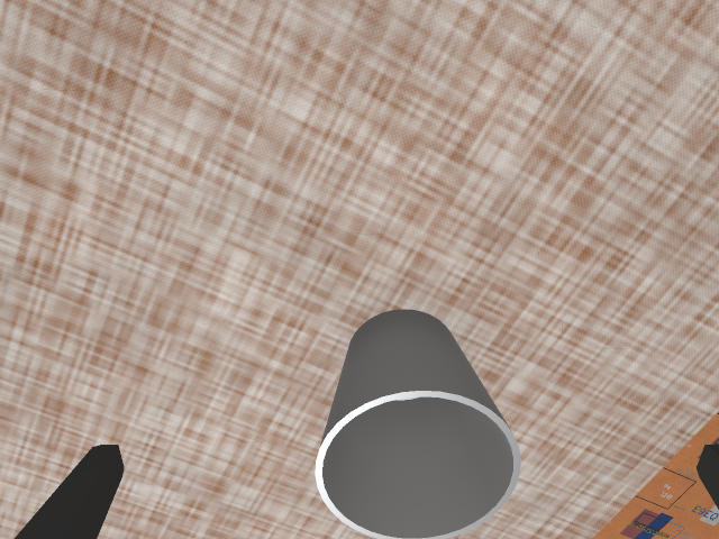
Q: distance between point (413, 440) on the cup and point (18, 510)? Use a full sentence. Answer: A string stretched from point (413, 440) on the cup to point (18, 510) would measure 10.4 inches.
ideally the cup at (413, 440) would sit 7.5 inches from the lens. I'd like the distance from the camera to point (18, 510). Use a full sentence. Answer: The range from the camera to point (18, 510) is 14.5 inches.
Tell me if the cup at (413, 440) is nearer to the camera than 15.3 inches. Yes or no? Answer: yes
